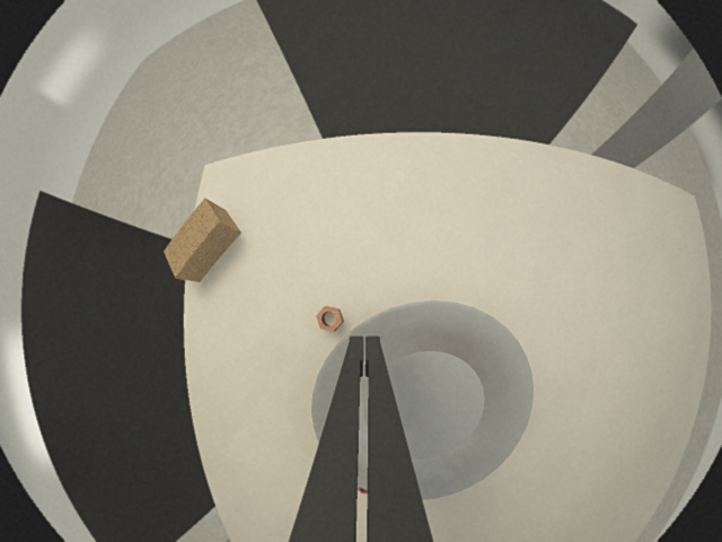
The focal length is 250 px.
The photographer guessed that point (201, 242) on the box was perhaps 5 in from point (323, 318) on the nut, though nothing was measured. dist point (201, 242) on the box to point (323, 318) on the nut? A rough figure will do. 4 in
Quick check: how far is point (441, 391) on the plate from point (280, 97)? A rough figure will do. 68 in
